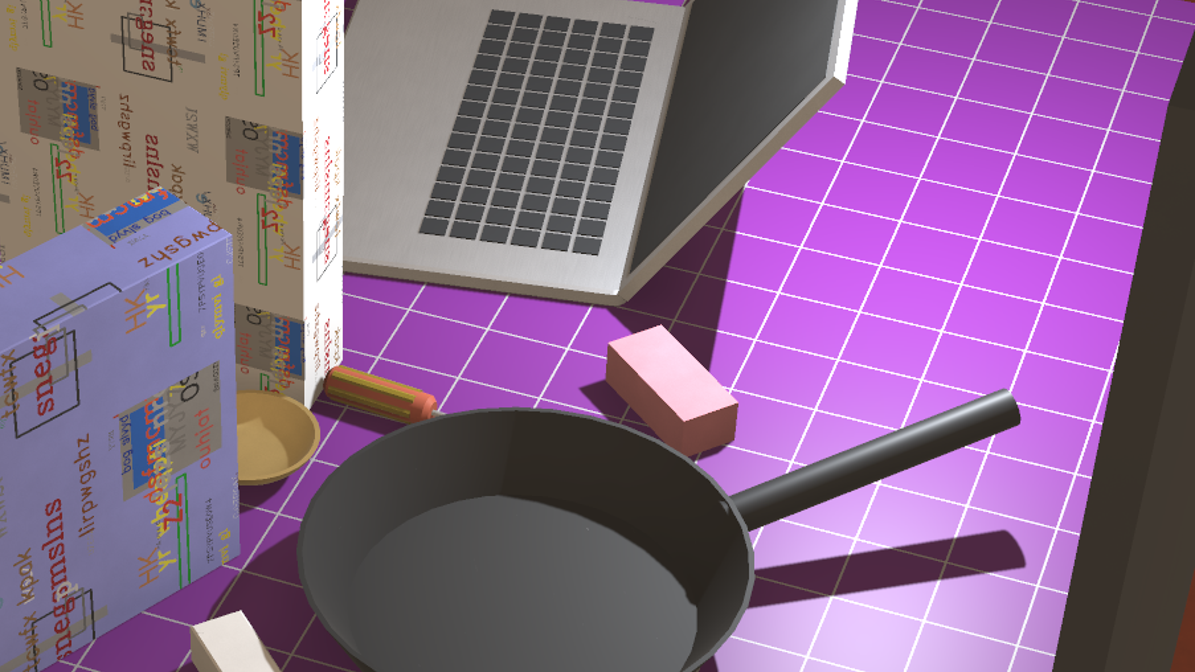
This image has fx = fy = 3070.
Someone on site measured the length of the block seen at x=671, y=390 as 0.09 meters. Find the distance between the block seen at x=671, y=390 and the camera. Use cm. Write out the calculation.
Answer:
Actual size ≈ 9.0 cm (as stated)
Edges: (621, 339), (721, 443)
Size in pixels = sqrt((721 - 621)^2 + (443 - 339)^2) = 144 px
Distance = focal length * actual size / size in pixels = 3070 * 9.0 / 144 = 191.9 cm
